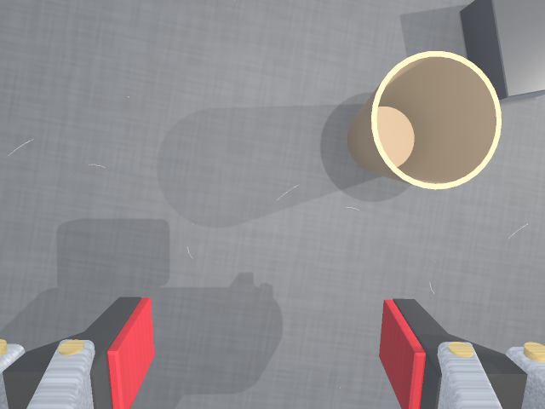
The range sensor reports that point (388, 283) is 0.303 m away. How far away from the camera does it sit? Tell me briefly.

Depth: 0.303 m.

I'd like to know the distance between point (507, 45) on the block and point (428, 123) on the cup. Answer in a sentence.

It comes to 0.07 m.

